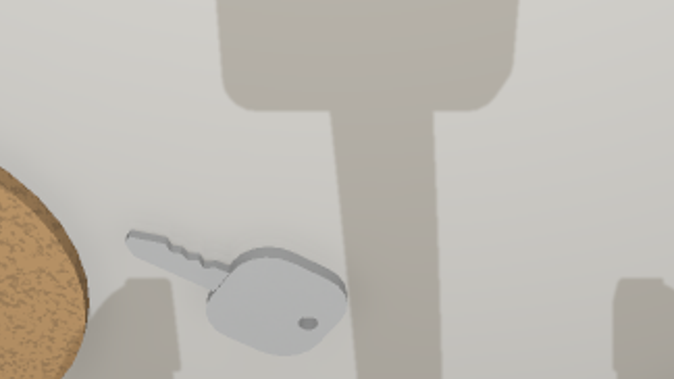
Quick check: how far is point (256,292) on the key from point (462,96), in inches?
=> 2.3
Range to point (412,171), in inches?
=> 7.2
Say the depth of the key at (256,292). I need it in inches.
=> 7.8
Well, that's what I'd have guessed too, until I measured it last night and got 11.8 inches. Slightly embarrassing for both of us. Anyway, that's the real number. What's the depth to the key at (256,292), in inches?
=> 11.8
